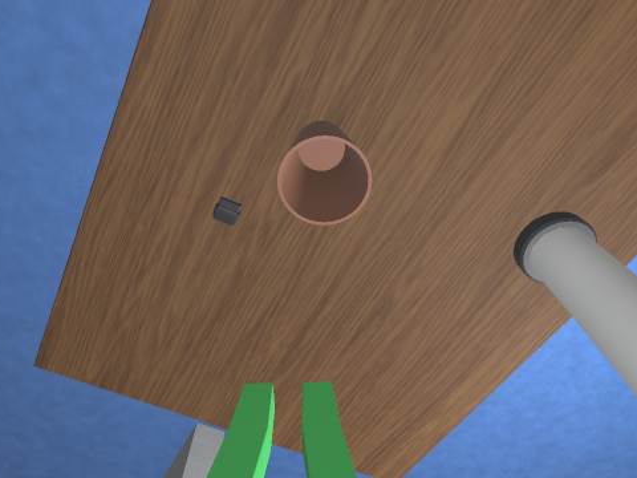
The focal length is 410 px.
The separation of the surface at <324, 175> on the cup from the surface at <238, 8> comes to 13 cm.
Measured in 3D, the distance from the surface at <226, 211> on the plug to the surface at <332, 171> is 9.5 cm.
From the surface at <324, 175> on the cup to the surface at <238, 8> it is 13 cm.
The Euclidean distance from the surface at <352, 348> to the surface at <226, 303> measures 13.8 cm.
